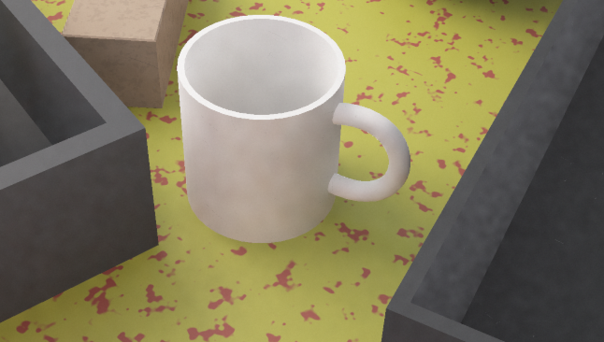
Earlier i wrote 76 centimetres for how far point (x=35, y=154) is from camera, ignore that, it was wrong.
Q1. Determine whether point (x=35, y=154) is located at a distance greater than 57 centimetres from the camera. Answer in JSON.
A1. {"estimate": false}

